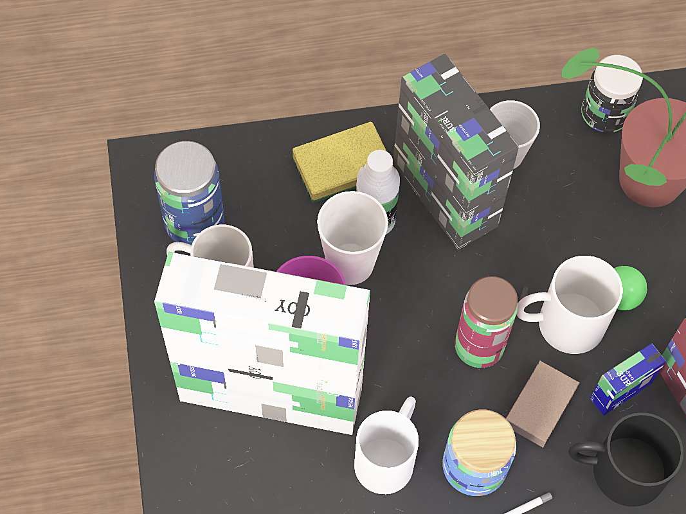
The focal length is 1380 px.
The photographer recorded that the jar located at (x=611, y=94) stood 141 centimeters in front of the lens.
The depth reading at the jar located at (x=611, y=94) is 141 centimeters.
